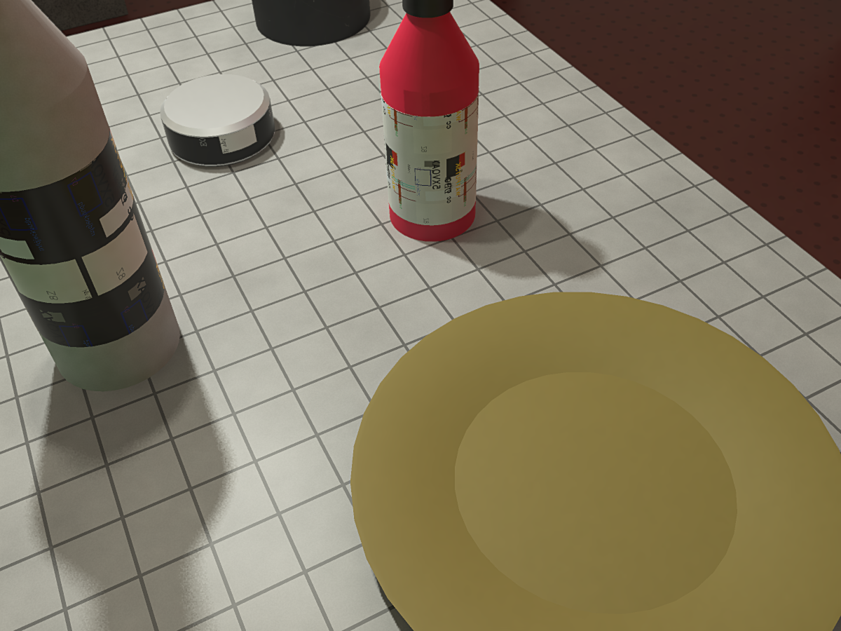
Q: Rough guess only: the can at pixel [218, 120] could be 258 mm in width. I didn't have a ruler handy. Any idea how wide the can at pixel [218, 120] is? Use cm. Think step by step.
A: Distance from the camera ≈ 64.0 cm
Opposite edges: (165, 130), (271, 111)
Size in pixels = √((271 − 165)² + (130 − 111)²) = 108 px
Focal length ≈ 840 px
Real size = distance from the camera × size in pixels ÷ focal length = 64.0 × 108 ÷ 840 = 8.2 cm
